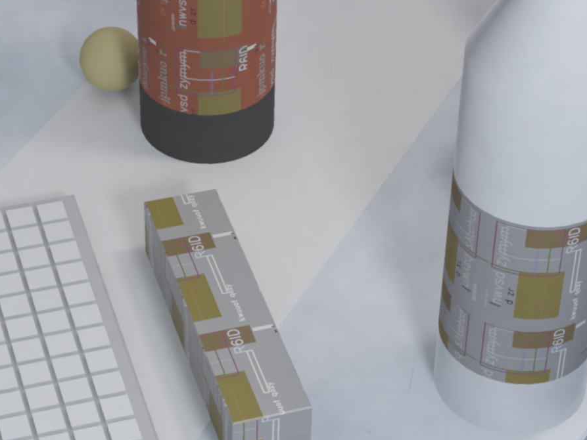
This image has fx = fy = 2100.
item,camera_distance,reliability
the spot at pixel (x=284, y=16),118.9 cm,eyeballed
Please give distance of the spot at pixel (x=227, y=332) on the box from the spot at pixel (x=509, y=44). Approx. 25.3 cm
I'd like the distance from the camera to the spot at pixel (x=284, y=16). Approx. 147.3 cm
